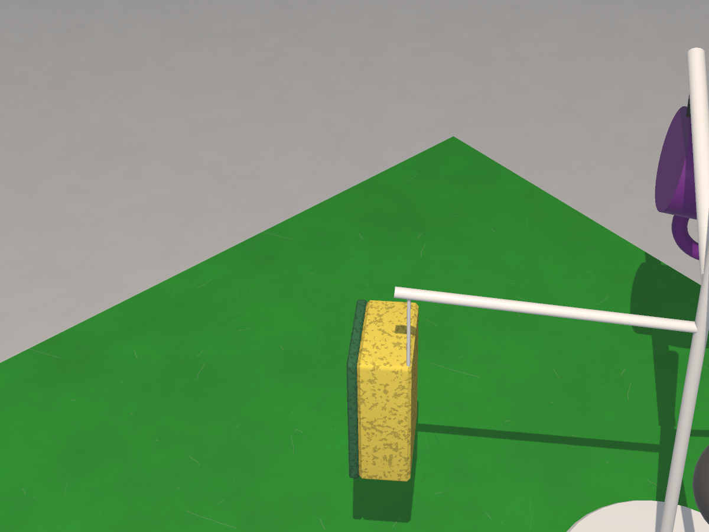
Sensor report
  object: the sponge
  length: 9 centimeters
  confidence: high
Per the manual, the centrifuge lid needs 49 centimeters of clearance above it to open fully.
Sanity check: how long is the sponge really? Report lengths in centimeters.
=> 9
